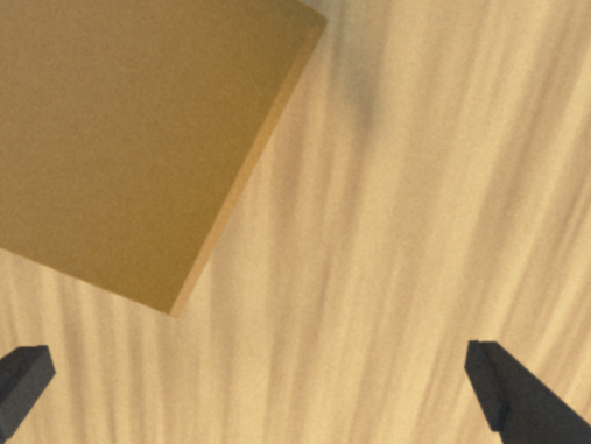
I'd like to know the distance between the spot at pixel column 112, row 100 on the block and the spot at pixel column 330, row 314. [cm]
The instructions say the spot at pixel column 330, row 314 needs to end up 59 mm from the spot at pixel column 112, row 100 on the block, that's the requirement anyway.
8 centimetres
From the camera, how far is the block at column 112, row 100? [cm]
5.1 centimetres
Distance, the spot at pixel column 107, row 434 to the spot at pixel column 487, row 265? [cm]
11.5 centimetres
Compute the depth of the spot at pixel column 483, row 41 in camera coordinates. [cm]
8.7 centimetres
